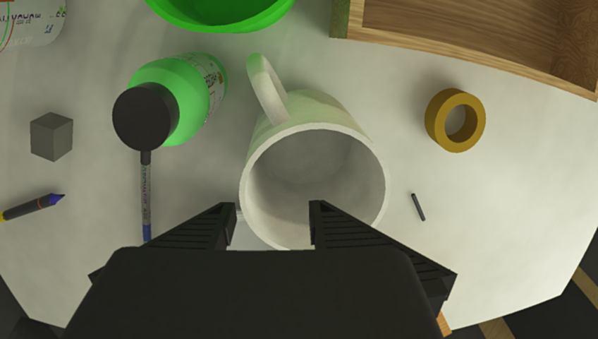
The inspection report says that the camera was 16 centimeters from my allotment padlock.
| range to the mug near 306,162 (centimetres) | 23.6 |
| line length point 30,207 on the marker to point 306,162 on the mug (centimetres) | 29.2 |
